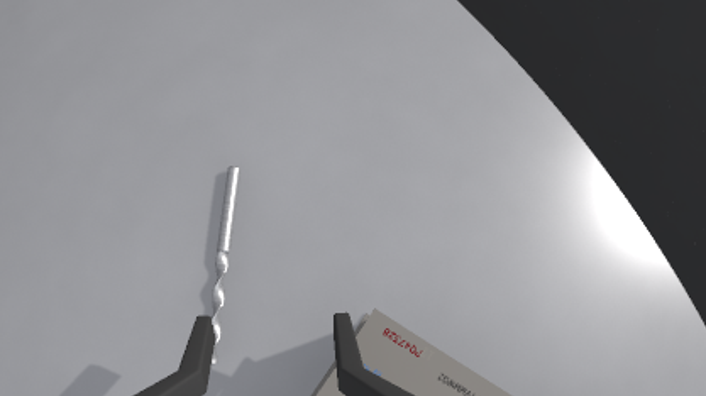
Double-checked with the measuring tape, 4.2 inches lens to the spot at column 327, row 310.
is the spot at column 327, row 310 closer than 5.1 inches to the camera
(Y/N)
Y
